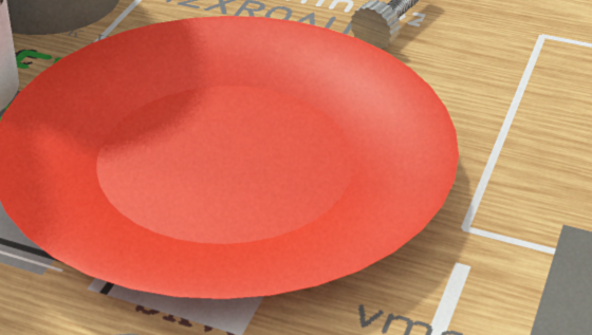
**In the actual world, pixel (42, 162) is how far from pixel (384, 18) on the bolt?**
About 150 mm

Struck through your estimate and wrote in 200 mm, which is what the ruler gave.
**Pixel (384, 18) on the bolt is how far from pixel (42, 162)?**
200 mm

